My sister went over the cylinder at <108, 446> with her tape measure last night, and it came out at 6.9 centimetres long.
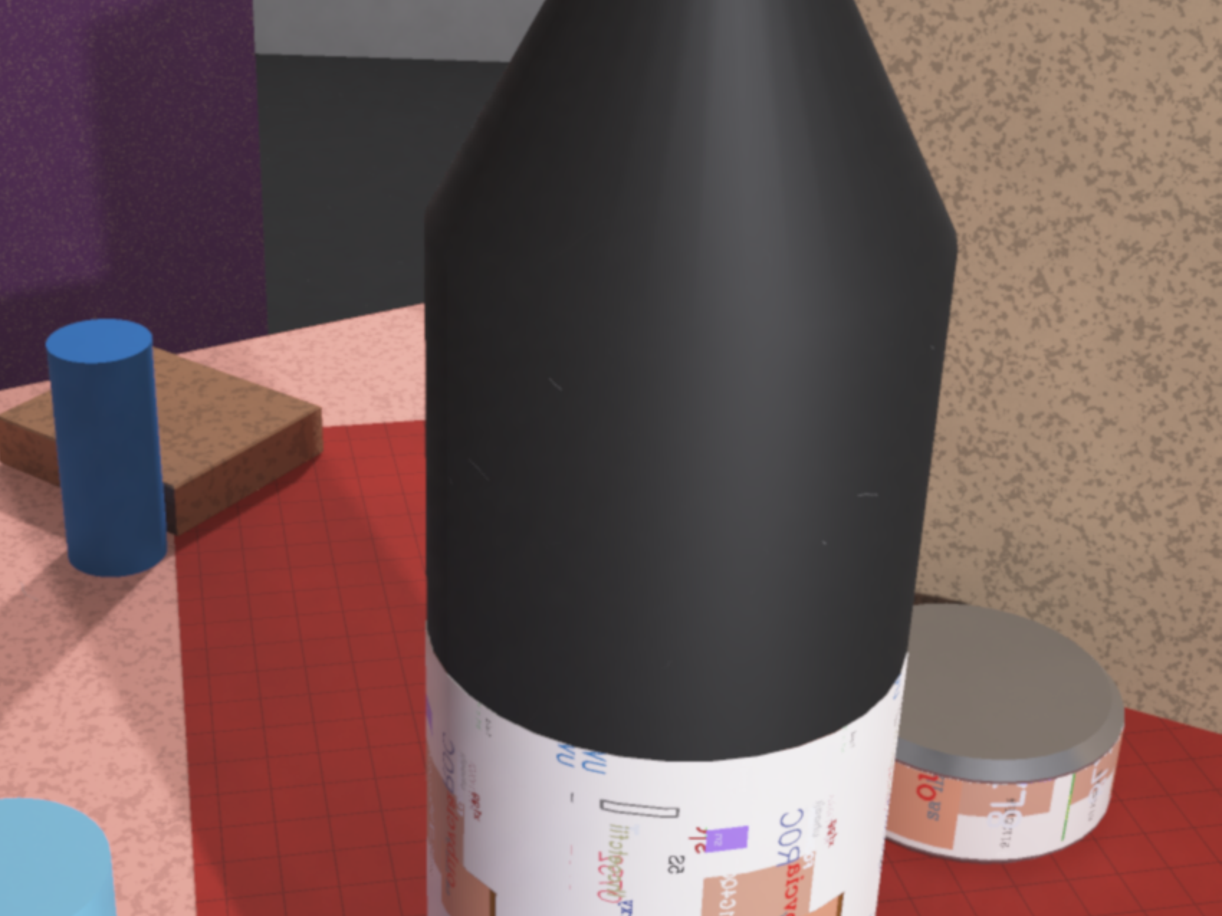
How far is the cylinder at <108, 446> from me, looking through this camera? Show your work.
Actual span = 6.9 cm (your figure)
Opposite edges: (97, 319), (118, 576)
Span in pixels = sqrt((118 - 97)^2 + (576 - 319)^2) = 258 px
Focal length ≈ 1980 px
Distance from the camera = focal length * actual span / span in pixels = 1980 * 6.9 / 258 = 53.0 cm
